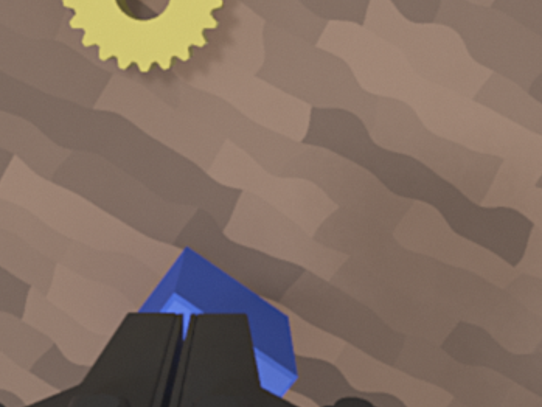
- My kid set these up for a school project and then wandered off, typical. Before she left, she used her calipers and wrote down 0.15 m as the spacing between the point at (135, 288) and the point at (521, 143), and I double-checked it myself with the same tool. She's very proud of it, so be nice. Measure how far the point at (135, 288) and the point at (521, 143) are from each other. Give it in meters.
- 0.15 m
